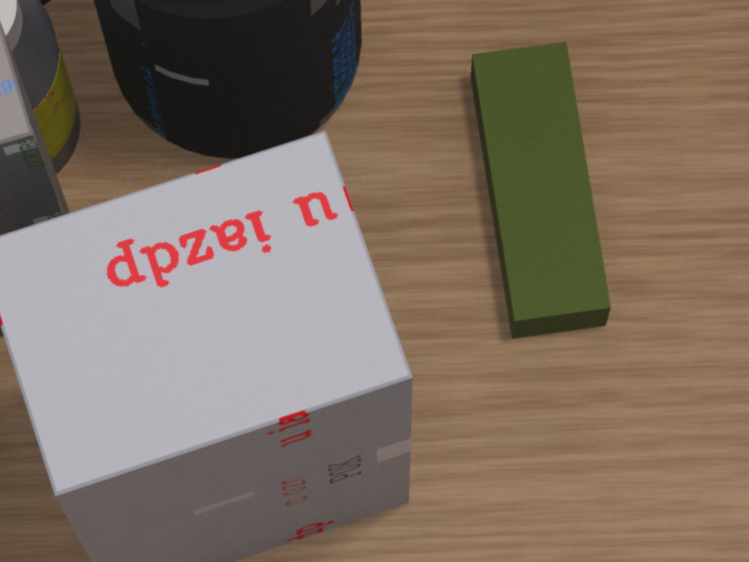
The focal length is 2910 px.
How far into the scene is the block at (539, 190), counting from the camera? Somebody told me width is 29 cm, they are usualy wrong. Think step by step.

Actual size ~ 3.1 cm
Edge pixels: (489, 197), (588, 182)
Size in pixels = sqrt((588 - 489)**2 + (197 - 182)**2) = 100 px
Depth = focal length * actual size / size in pixels = 2910 * 3.1 / 100 = 90.2 cm
